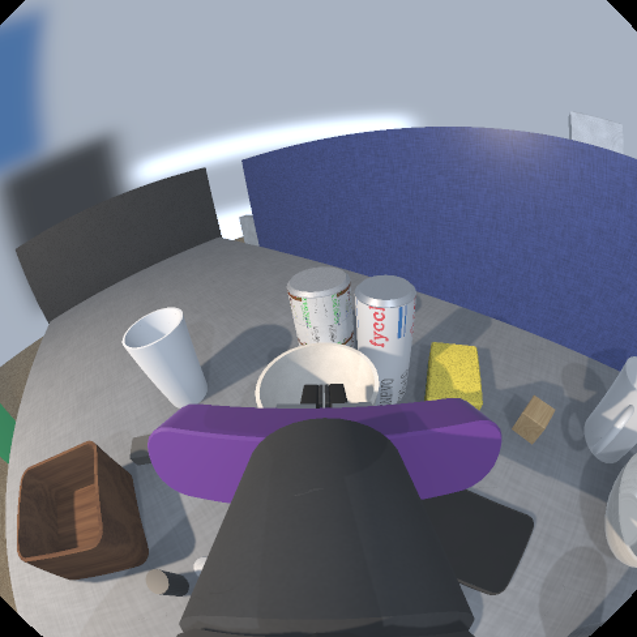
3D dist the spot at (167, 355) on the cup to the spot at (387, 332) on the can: 22 centimeters.
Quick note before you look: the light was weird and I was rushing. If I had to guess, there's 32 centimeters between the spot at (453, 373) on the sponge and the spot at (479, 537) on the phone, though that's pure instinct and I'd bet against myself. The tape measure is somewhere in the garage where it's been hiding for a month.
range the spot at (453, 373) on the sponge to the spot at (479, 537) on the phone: 16.5 centimeters.
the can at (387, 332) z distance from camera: 21.1 centimeters.
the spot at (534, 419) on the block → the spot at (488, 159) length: 47.4 centimeters.
